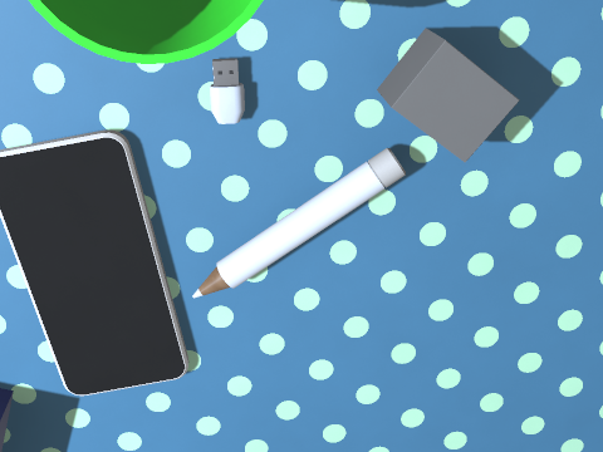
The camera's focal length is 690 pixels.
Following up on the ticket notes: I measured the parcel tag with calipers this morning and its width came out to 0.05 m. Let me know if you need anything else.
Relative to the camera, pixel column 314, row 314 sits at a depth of 0.4 m.
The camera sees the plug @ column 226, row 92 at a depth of 0.33 m.
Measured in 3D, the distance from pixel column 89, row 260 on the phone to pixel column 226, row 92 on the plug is 0.12 m.
